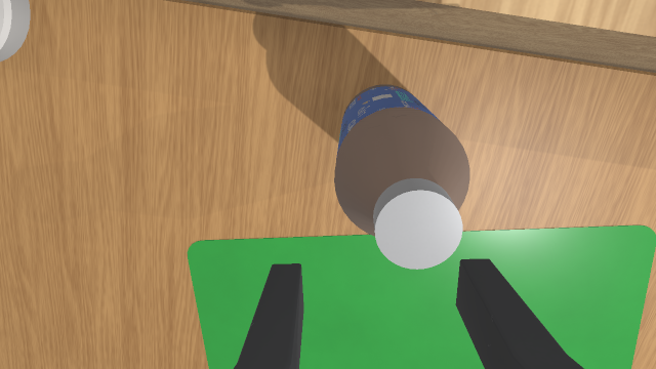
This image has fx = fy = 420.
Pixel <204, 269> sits 37 cm from the camera.
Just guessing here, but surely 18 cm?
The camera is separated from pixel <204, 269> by 37 cm.
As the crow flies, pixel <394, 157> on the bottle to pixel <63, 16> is 28 cm.
